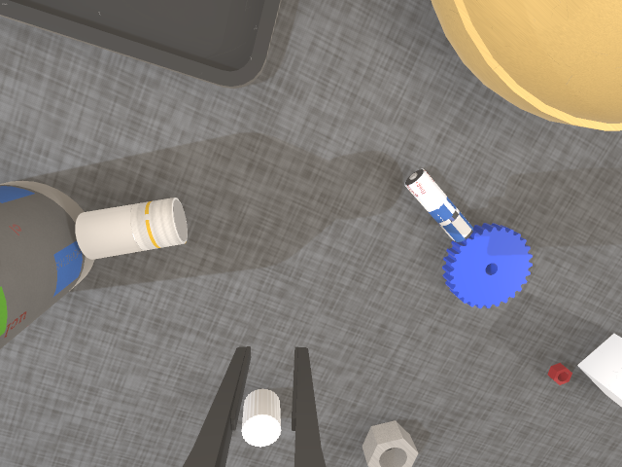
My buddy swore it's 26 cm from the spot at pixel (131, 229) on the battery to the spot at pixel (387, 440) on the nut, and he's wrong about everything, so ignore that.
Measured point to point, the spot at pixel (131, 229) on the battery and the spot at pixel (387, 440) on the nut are 21.7 cm apart.
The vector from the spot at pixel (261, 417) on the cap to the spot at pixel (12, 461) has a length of 17.4 cm.
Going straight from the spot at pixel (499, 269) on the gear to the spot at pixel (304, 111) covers 15.7 cm.
